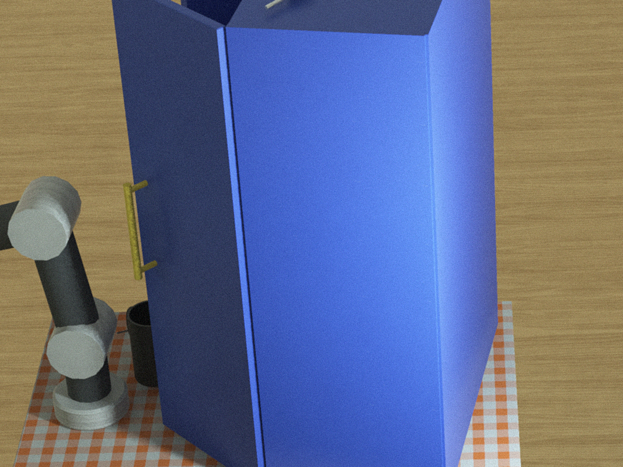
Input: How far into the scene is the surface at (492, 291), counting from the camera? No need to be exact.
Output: 3.2 m
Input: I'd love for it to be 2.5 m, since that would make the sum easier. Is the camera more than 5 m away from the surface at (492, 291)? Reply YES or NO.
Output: NO
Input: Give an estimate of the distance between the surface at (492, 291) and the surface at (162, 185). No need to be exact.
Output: 0.6 m
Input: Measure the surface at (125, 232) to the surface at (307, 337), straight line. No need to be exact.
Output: 2.6 m
